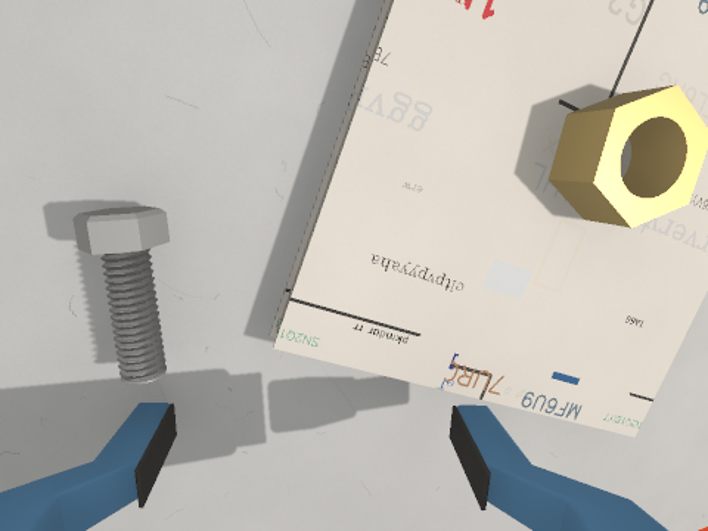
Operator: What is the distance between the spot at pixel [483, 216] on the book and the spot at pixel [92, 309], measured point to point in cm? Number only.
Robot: 11.2
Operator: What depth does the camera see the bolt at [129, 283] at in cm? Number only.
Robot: 10.7
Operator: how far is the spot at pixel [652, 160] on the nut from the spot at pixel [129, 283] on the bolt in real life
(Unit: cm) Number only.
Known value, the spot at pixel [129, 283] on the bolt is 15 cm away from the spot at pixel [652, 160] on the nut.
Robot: 15
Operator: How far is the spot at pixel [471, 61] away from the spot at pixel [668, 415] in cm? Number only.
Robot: 16.4
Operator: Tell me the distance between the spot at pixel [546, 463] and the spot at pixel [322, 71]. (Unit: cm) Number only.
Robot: 16.4
